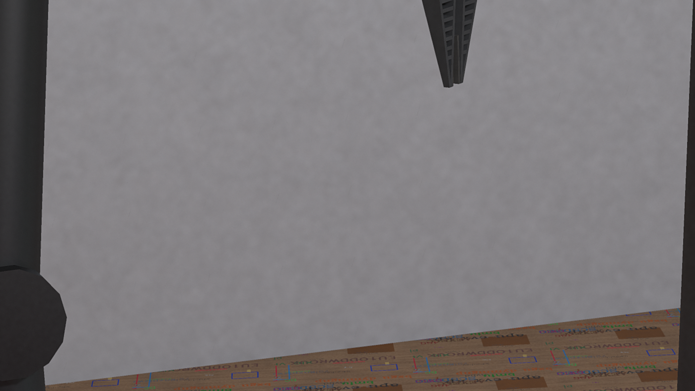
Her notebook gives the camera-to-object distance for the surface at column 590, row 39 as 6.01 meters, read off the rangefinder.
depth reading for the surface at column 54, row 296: 2.05 meters
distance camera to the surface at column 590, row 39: 6.01 meters
